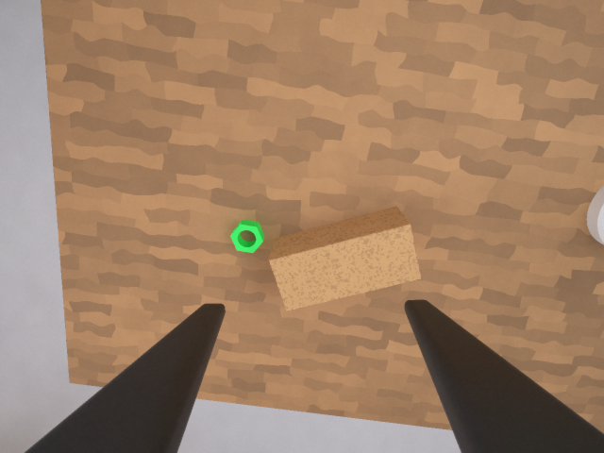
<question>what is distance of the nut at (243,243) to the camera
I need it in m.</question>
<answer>around 0.441 m</answer>
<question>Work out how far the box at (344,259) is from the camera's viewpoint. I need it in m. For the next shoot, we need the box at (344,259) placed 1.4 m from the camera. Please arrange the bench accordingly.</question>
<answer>around 0.389 m</answer>
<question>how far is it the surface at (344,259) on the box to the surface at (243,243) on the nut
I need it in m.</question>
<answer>around 0.123 m</answer>
